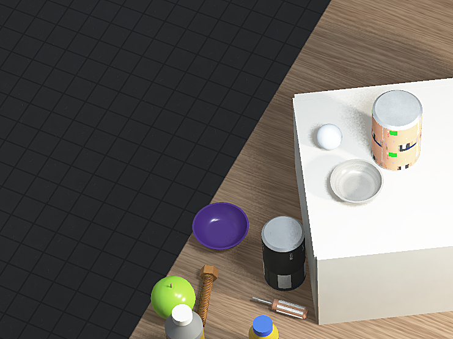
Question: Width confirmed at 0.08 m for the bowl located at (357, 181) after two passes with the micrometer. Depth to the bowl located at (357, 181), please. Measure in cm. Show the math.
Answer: Physical span = 8.0 cm (given)
Edges: (330, 181), (383, 181)
Apparent span = 383 - 330 = 53 px
Focal length ~ 1930 px
Depth = focal length * physical span / apparent span = 1930 * 8.0 / 53 = 291.3 cm
